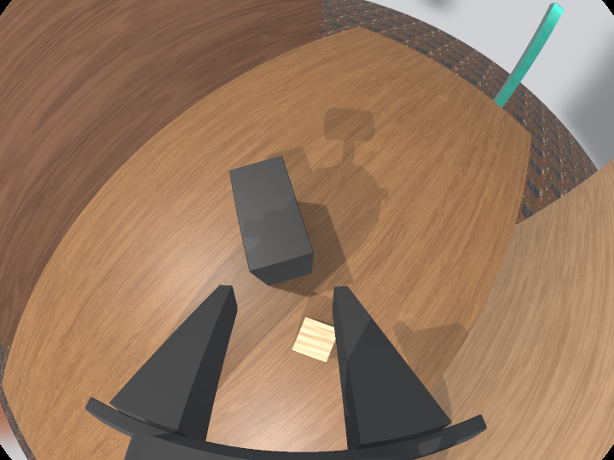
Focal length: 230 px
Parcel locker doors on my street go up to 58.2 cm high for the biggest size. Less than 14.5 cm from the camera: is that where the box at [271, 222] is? No.
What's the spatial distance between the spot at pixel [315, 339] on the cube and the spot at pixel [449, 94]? Roughly 58.2 cm.
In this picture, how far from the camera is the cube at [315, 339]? Roughly 21.6 cm.
